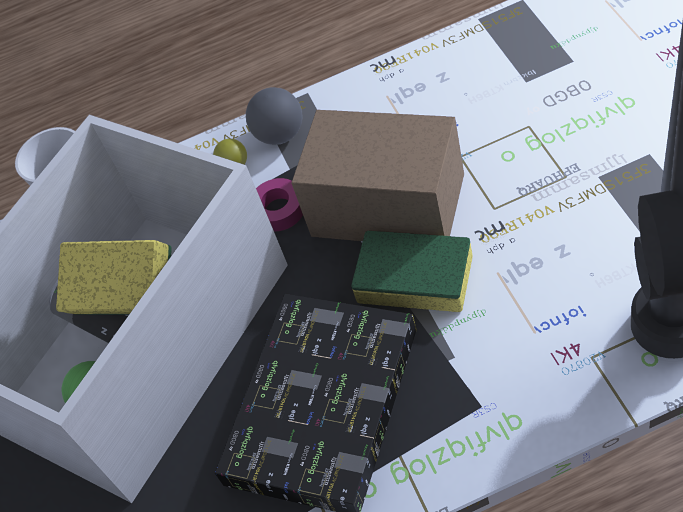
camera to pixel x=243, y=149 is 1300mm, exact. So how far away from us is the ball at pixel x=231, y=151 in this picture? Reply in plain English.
It's 1289mm away.
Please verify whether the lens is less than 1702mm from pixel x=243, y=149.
Yes.
